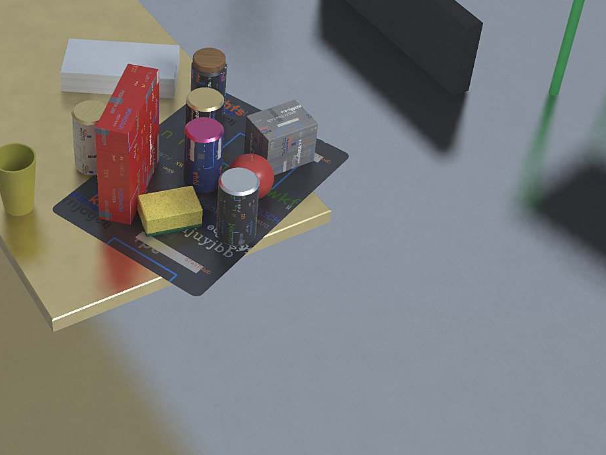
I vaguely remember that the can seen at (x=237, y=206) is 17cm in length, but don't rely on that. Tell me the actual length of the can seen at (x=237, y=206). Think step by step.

Distance from the camera ≈ 198.9 cm
Opposite edges: (236, 245), (239, 168)
Apparent size = √((239 - 236)² + (245 - 168)²) = 77 px
Focal length ≈ 1220 px
Actual size = distance from the camera × apparent size / focal length = 198.9 × 77 / 1220 = 12.6 cm
